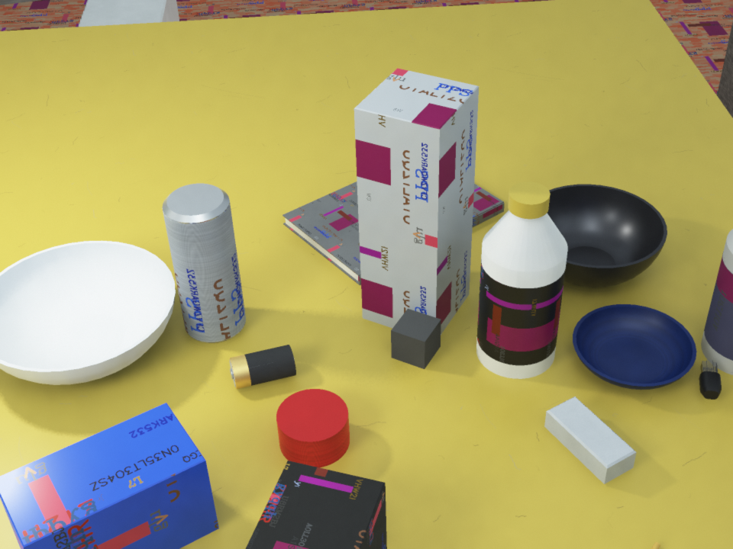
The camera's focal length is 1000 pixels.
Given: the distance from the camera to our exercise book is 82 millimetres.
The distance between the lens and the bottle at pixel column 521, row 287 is 755 millimetres.
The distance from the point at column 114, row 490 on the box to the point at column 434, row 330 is 297 millimetres.
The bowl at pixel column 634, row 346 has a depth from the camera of 835 millimetres.
